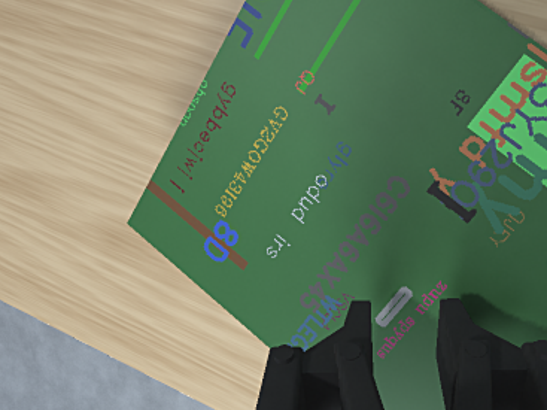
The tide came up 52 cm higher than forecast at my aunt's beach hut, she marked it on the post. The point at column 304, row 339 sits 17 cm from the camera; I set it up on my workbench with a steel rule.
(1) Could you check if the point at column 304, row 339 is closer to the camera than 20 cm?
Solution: Yes.
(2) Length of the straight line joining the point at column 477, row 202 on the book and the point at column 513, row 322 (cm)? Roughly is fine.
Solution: 4 cm
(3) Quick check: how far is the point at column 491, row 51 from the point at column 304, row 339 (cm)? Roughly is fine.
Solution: Straight line: 11 cm.
